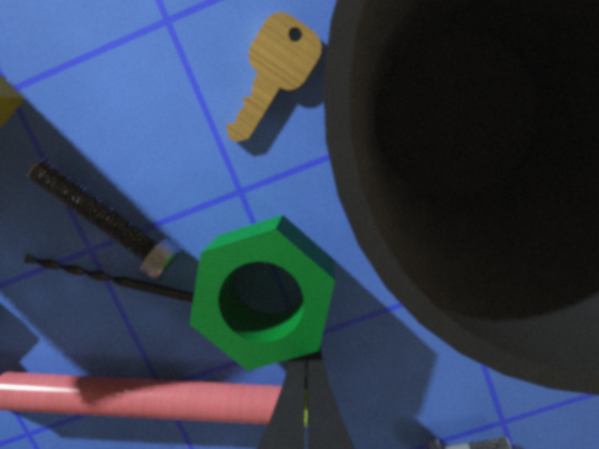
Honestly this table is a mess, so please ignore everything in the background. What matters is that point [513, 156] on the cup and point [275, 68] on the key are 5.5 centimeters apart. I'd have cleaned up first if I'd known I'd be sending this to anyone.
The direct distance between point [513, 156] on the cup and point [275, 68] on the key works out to 5.5 centimeters.
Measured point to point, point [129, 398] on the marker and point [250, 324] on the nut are 3.6 centimeters apart.
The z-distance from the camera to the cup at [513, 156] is 9.1 centimeters.
